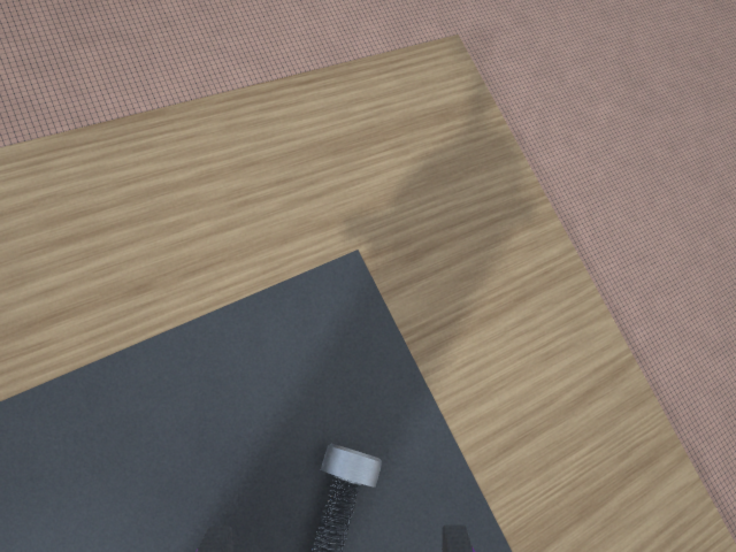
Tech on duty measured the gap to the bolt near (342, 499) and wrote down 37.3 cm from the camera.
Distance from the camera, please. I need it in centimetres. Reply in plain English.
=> Relative to the camera, the bolt near (342, 499) sits at a depth of 37.3 cm.
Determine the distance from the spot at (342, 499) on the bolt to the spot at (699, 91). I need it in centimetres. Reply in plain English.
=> The distance from the spot at (342, 499) on the bolt to the spot at (699, 91) is 246.6 cm.
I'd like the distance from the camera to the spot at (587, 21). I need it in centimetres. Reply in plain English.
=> In camera coordinates, the spot at (587, 21) has a depth of 209.6 cm.
